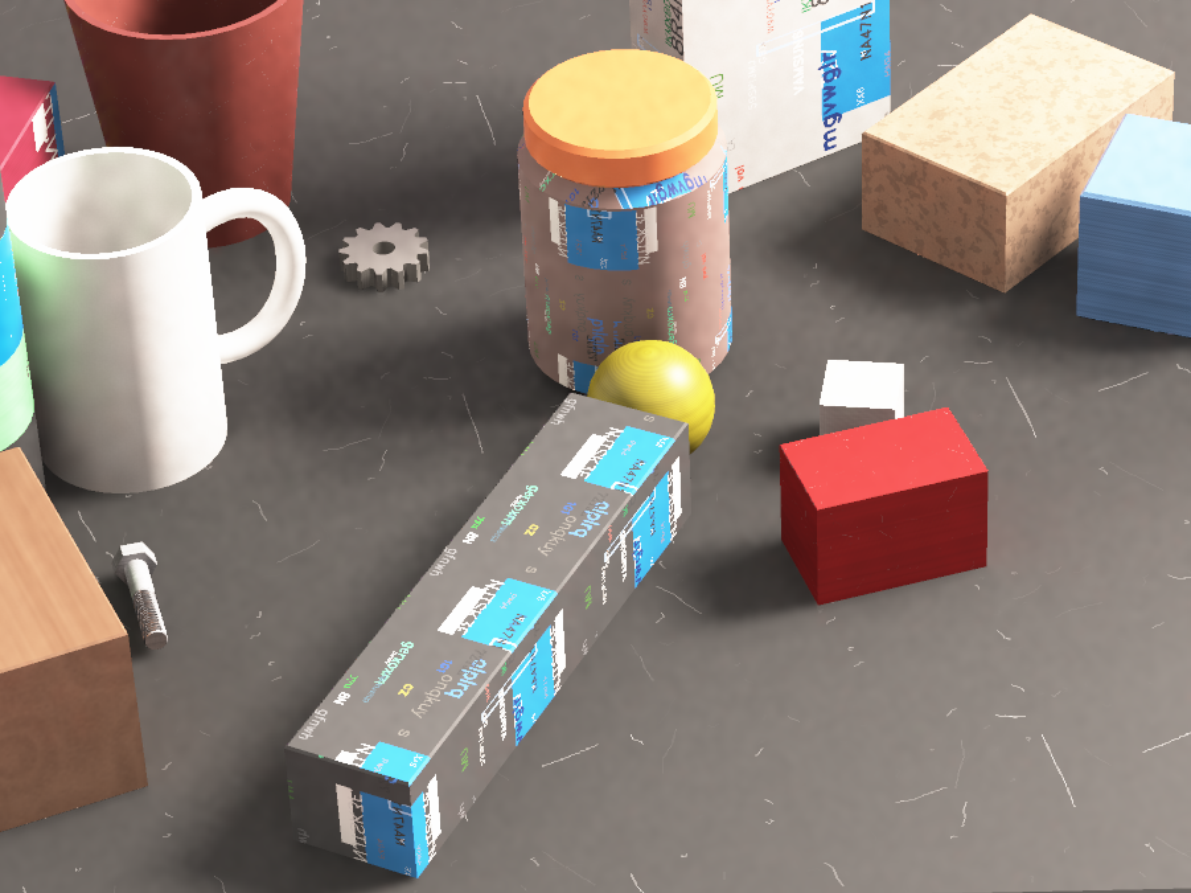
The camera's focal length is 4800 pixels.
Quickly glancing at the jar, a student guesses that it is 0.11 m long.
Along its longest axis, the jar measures 0.1 m.
